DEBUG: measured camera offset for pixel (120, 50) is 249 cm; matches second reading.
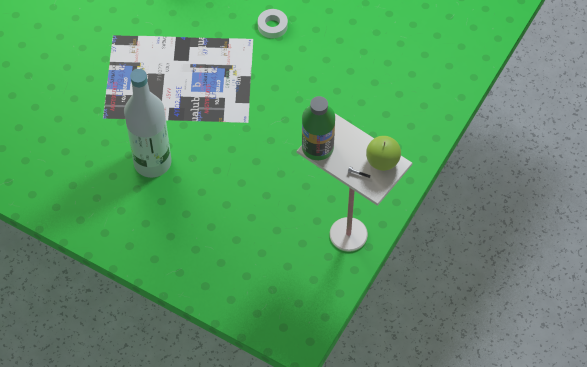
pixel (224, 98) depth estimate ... 244 cm
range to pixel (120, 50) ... 249 cm
